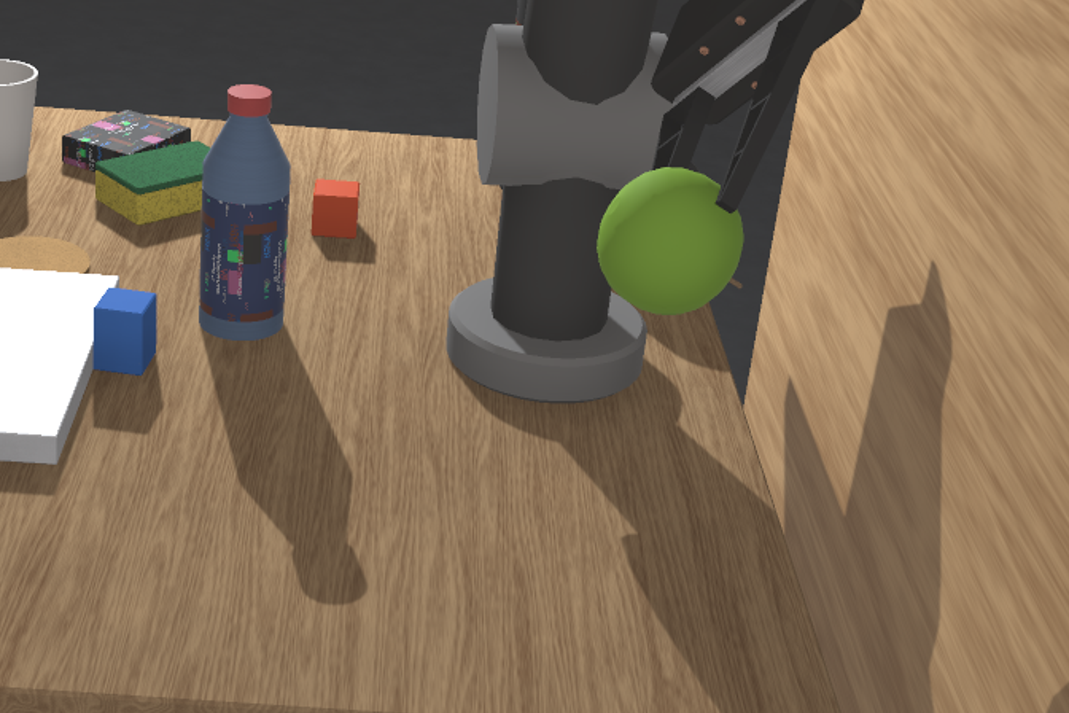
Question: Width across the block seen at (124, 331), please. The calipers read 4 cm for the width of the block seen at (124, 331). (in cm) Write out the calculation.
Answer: Physical size = 4.0 cm (as stated)
No estimate is needed, so the answer is 4.0 cm.
